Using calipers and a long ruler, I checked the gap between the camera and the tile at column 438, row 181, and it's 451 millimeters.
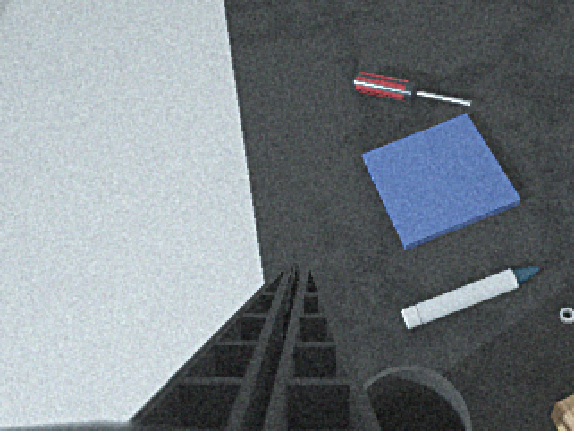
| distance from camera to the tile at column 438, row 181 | 451 millimeters |
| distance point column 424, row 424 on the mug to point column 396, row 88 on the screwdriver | 271 millimeters |
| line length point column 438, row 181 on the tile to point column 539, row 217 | 78 millimeters |
